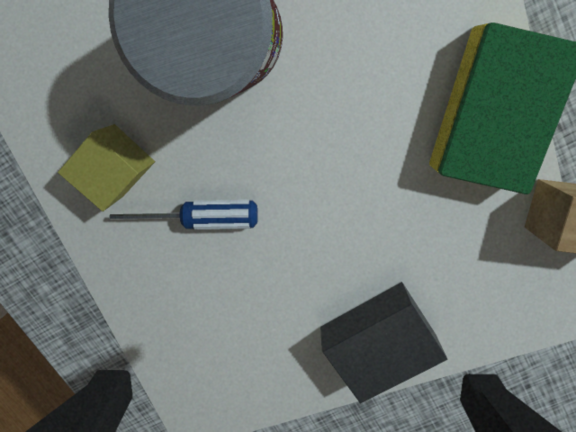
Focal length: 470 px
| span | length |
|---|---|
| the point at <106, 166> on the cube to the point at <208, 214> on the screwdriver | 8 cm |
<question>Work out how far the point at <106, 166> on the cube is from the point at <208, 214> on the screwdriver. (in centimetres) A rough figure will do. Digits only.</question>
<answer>8</answer>
